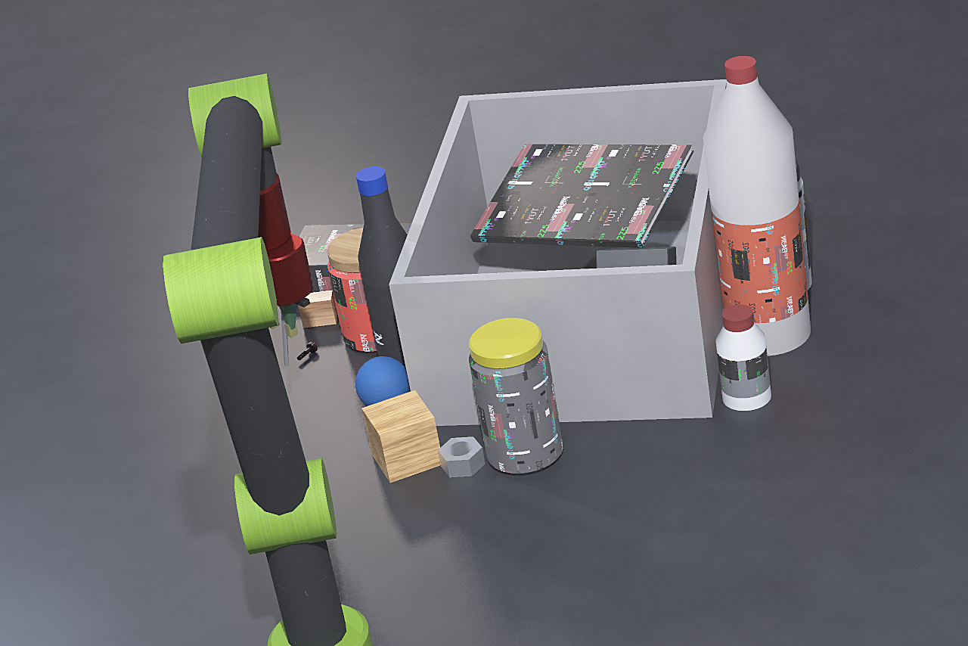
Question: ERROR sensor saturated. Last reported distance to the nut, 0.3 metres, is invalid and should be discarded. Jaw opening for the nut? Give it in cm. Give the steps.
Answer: Depth ≈ 223.8 cm
Endpoints: (440, 461), (483, 453)
Apparent size = √((483 - 440)² + (461 - 453)²) = 44 px
Focal length ≈ 2290 px
Actual size = depth × apparent size / focal length = 223.8 × 44 / 2290 = 4.3 cm
